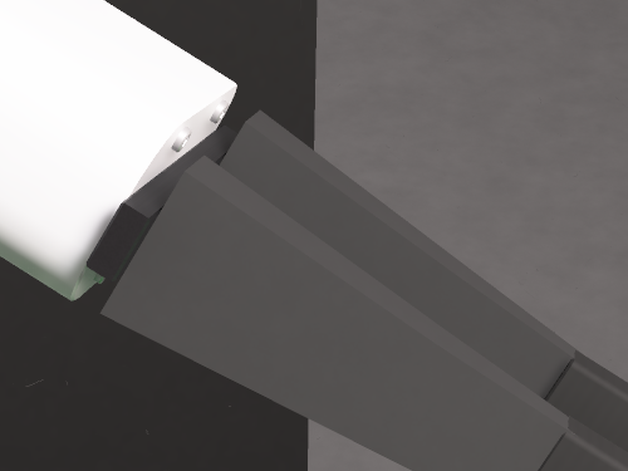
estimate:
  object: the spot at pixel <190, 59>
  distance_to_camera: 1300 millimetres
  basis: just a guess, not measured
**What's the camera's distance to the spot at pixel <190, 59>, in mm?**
The camera sees the spot at pixel <190, 59> at a depth of 391 millimetres.

